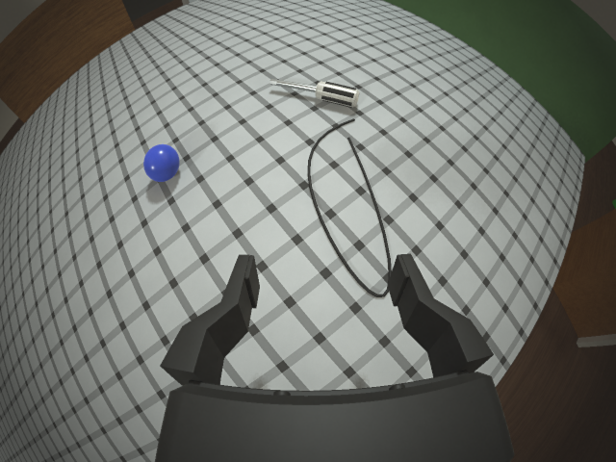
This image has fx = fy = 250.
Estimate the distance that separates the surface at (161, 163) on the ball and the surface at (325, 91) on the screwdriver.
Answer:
The vector from the surface at (161, 163) on the ball to the surface at (325, 91) on the screwdriver has a length of 8.2 in.
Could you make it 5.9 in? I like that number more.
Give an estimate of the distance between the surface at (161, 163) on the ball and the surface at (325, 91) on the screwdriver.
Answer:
The 3D distance between the surface at (161, 163) on the ball and the surface at (325, 91) on the screwdriver comes to 8.2 in.
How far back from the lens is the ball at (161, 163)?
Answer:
Seen from the camera, the ball at (161, 163) lies at a depth of 8.7 in.
